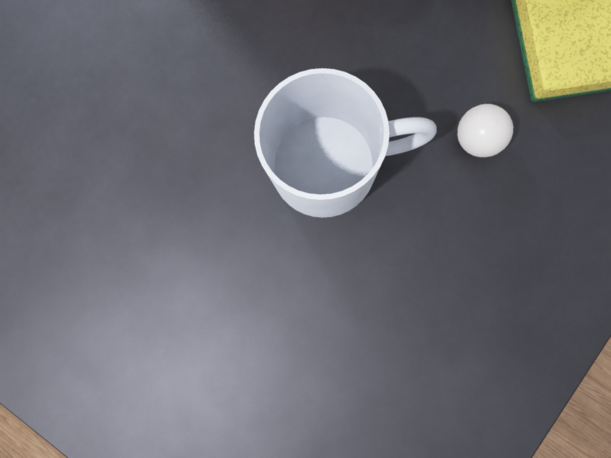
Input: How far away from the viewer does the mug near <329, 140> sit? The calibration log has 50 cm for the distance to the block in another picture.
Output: 36 cm.
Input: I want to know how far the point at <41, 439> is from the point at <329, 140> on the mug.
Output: 106.8 cm.
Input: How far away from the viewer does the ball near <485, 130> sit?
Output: 32.2 cm.
